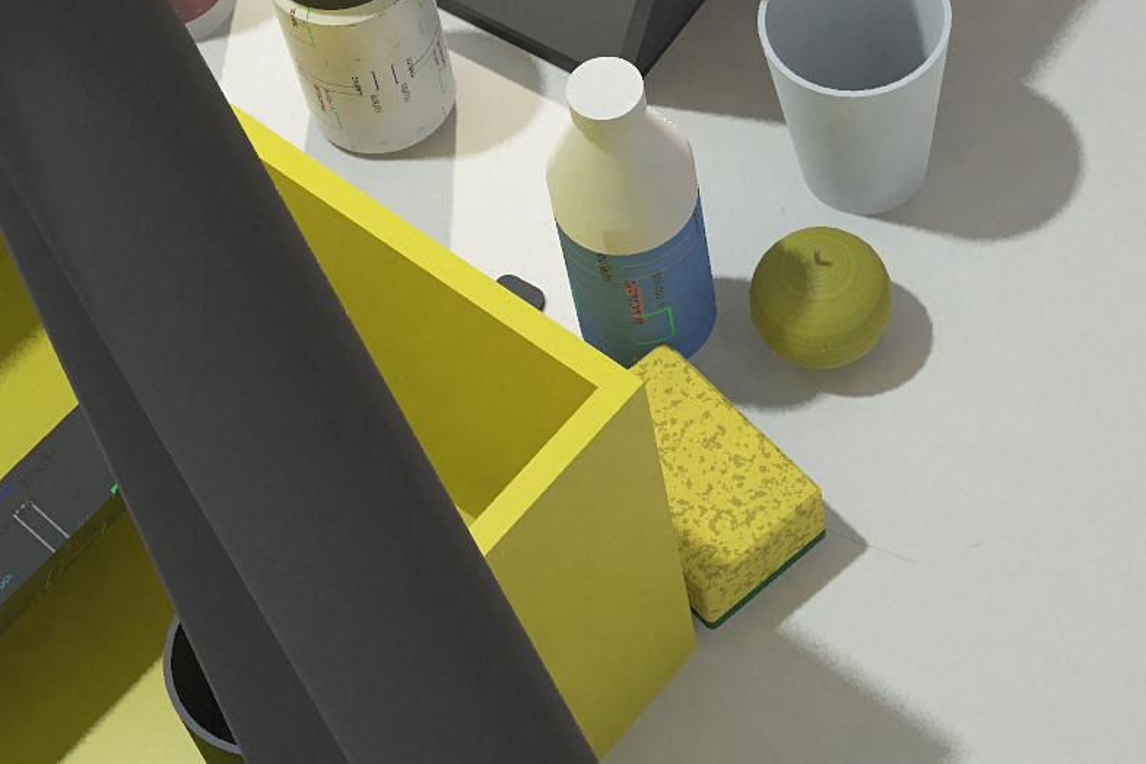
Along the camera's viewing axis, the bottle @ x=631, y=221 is 1154 mm out.
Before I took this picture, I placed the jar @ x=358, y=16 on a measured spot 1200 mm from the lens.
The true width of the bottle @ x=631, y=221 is 56 mm.
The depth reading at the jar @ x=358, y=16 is 1200 mm.
